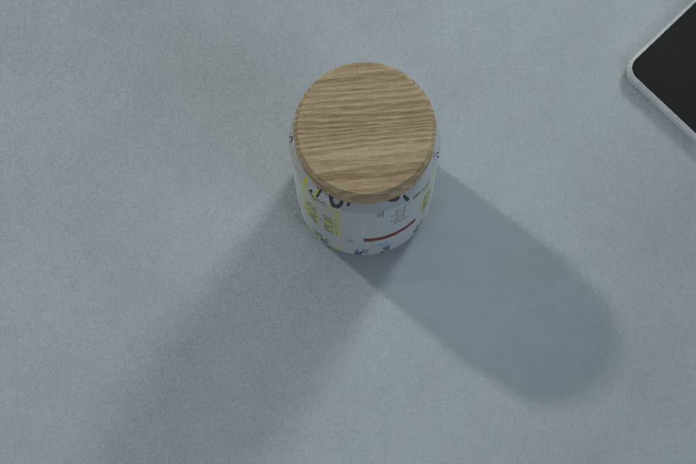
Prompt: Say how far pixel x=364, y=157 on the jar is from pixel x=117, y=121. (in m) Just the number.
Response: 0.194

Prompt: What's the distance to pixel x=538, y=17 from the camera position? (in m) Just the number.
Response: 0.86

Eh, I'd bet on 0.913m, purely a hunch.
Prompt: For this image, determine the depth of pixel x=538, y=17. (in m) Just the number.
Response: 0.86

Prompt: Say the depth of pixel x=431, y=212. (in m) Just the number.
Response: 0.833

